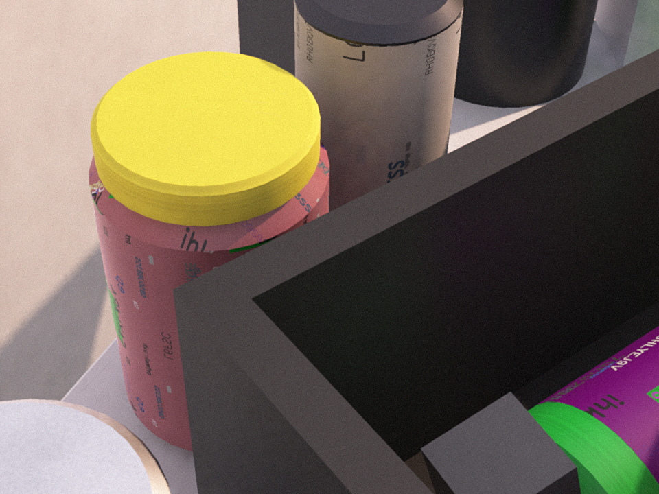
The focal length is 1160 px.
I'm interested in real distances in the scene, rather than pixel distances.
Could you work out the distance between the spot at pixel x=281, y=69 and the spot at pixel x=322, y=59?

1.6 cm.

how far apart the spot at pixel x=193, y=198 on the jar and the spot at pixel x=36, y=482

8.9 cm.

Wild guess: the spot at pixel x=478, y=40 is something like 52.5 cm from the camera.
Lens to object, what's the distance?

51.2 cm.

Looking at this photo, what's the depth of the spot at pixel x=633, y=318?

43.8 cm.

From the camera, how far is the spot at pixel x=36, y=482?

25.7 cm.

